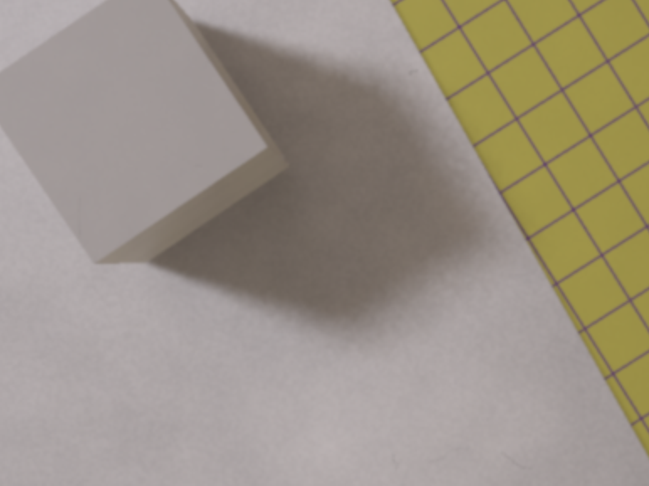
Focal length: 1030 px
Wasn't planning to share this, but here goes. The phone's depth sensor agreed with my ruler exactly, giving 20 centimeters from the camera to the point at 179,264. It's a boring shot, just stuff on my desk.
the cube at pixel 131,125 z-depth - 16.7 centimeters
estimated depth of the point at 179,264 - 20 centimeters
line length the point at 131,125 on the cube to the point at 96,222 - 1.6 centimeters
